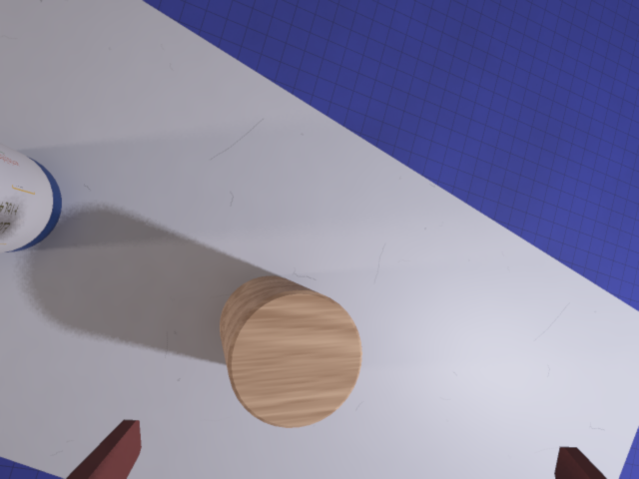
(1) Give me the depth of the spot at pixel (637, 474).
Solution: 33.1 cm, roughly.
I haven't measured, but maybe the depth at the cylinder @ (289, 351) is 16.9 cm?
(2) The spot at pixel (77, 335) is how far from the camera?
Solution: I'd estimate 23 cm.
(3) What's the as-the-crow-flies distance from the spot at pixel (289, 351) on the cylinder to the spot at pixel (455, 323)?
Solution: I'd say 15.2 cm.
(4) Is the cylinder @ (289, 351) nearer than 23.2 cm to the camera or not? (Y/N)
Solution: Y
